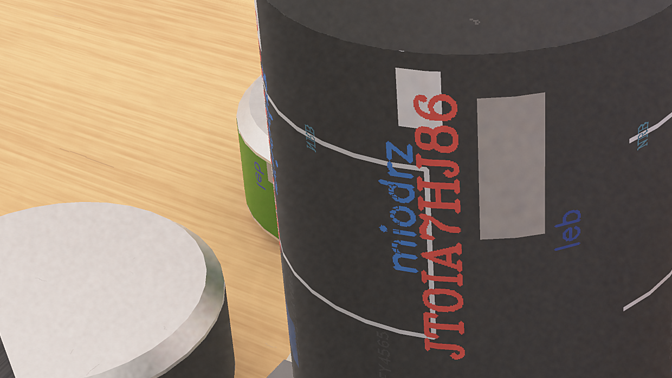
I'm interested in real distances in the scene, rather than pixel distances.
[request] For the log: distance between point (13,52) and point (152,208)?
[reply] ~12.6 cm.
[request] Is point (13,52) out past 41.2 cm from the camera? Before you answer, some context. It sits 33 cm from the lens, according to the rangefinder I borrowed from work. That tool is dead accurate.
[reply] Nope.
